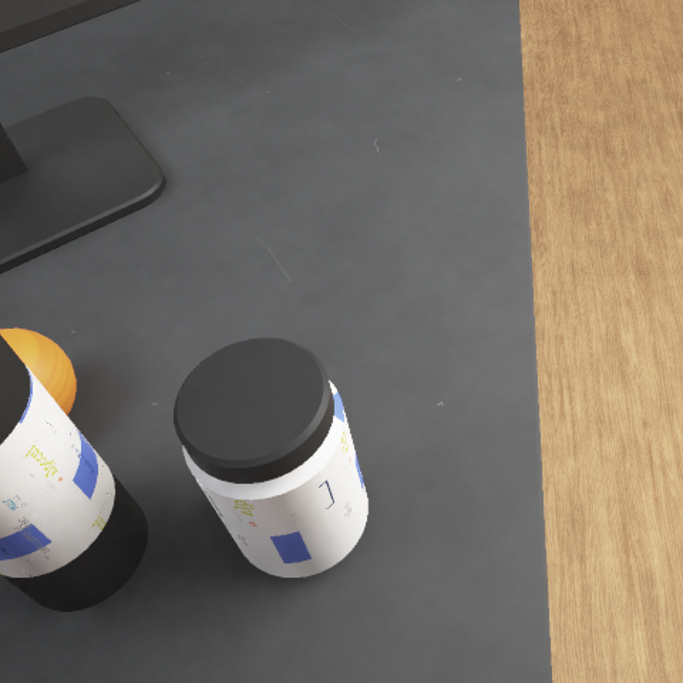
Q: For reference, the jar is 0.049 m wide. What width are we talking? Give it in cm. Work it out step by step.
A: Actual size: about 4.9 cm (given)
So the width is 4.9 cm.
